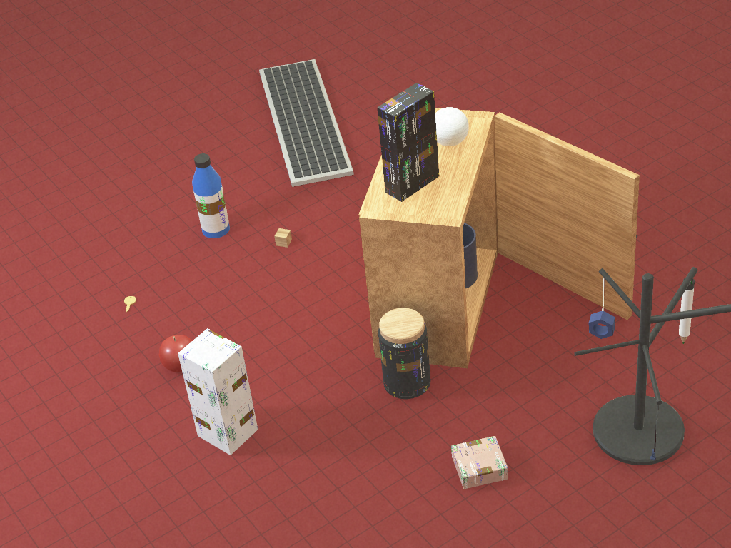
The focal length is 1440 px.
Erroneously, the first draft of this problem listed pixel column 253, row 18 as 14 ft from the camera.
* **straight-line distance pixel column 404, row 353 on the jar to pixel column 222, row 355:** 1 ft
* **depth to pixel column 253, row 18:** 11.4 ft
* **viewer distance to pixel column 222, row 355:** 7.6 ft
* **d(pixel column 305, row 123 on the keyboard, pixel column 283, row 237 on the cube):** 1.3 ft
